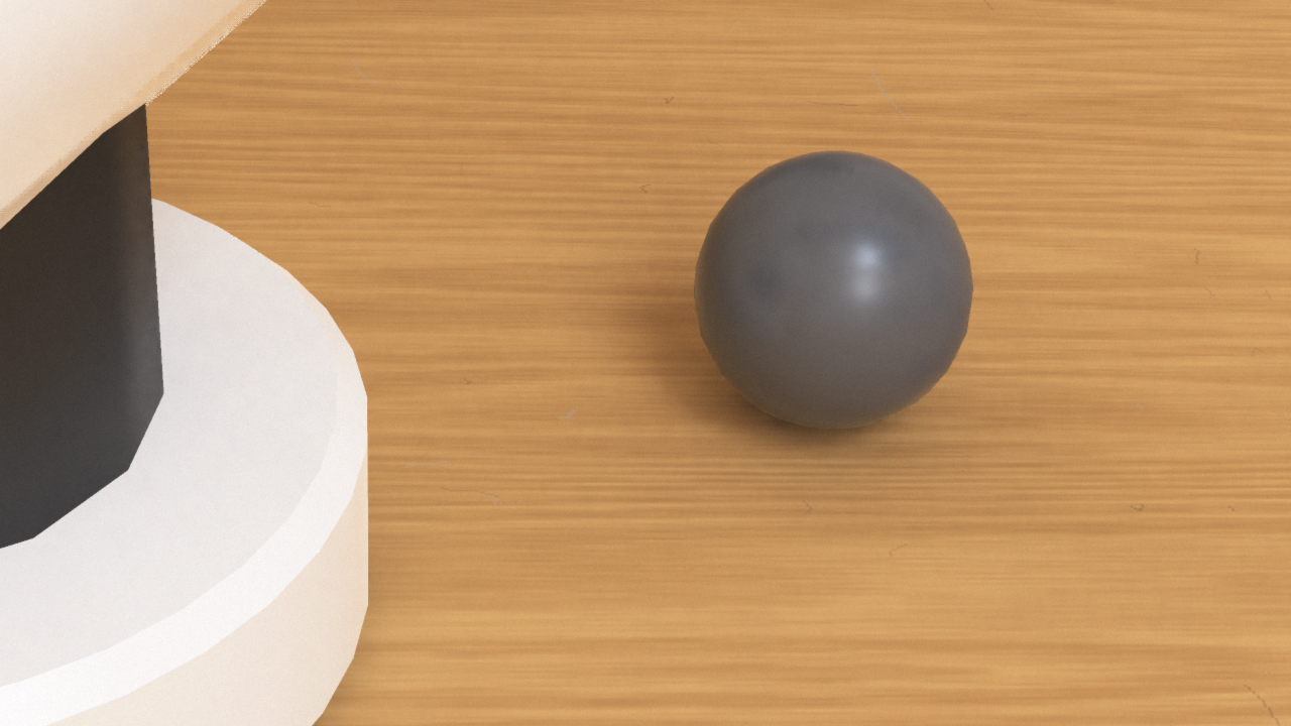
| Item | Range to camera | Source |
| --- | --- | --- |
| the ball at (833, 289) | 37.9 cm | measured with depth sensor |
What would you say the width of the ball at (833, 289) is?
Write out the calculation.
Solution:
Distance = 37.9 cm (as stated)
Edge pixels: (709, 352), (957, 228)
Span in the image = sqrt((957 - 709)^2 + (352 - 228)^2) = 277 px
Focal length: about 2510 px
Real span = distance * span in the image / focal length = 37.9 * 277 / 2510 = 4.2 cm
